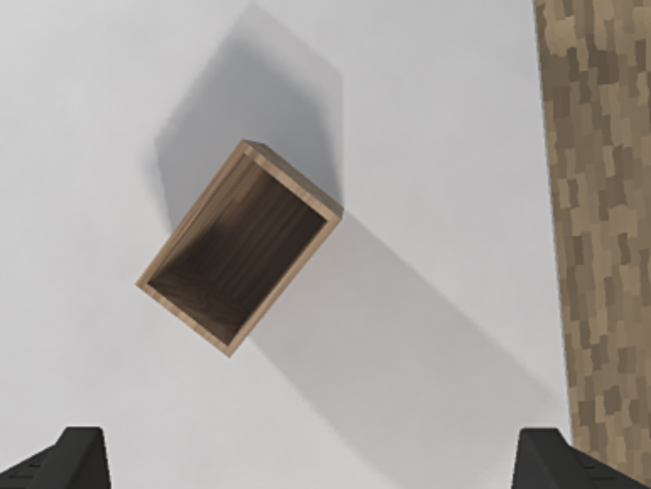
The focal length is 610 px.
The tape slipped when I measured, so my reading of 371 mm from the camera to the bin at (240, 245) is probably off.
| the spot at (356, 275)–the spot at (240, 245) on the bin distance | 78 mm |
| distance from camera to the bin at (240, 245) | 400 mm |
